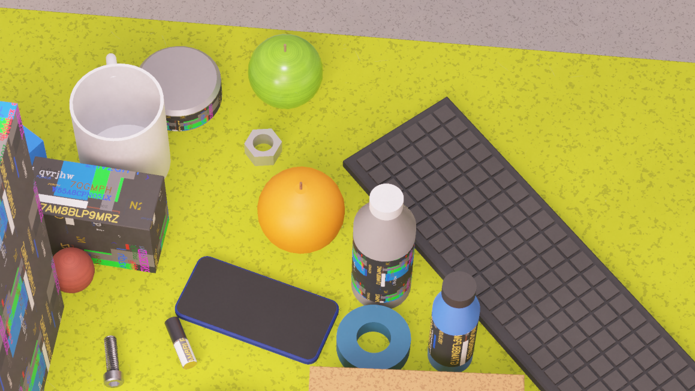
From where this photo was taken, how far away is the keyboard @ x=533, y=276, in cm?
about 179 cm
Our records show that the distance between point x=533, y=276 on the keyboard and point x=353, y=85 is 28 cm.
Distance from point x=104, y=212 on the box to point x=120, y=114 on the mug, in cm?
about 16 cm
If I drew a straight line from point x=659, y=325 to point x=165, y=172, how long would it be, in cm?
about 49 cm
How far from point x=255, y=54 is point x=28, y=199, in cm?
about 36 cm
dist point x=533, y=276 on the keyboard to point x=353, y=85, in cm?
28 cm
